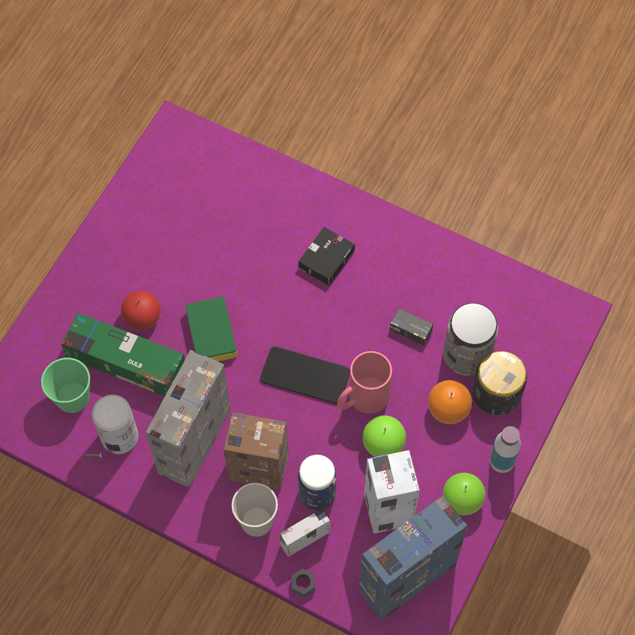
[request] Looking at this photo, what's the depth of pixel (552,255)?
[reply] 3.47 m
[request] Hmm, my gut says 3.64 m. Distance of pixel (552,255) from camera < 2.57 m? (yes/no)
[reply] No
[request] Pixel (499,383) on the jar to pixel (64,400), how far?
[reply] 0.77 m
